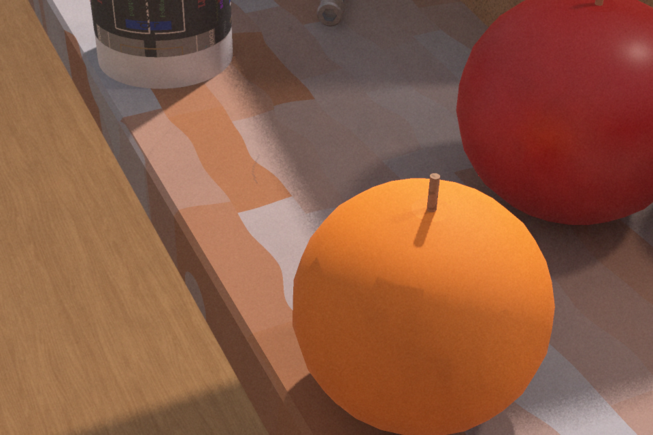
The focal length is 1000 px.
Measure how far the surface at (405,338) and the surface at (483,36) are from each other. 142 mm.
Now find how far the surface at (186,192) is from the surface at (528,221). 124 mm.
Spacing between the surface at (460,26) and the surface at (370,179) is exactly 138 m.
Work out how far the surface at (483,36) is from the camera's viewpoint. 342 mm.
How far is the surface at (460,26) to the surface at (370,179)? It looks closer to 138 mm, so I'd double-check that 138 m.
